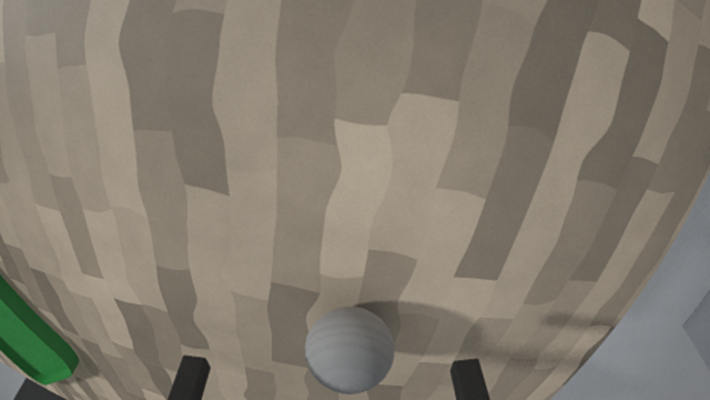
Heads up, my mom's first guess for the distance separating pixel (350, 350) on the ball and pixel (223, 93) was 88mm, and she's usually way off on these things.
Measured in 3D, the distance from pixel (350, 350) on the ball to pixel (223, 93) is 106mm.
